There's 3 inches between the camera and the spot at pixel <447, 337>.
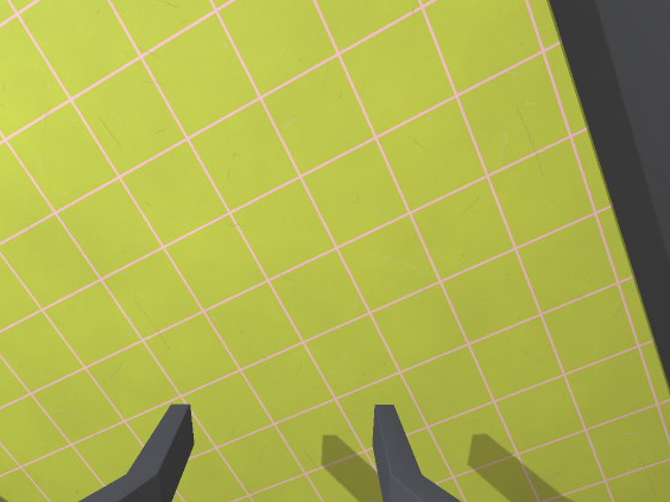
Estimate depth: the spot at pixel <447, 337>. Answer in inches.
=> 3
